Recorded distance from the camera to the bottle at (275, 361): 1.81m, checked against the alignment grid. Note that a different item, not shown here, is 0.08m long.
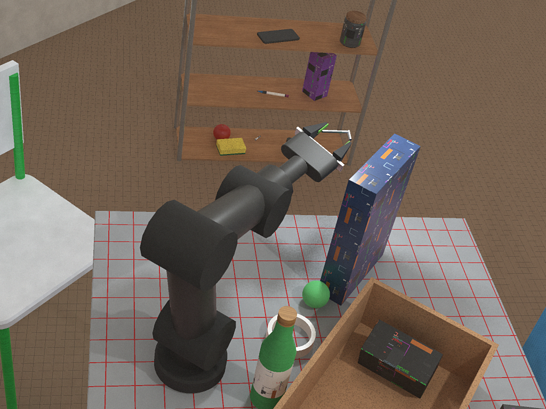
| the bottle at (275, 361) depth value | 1.81m. |
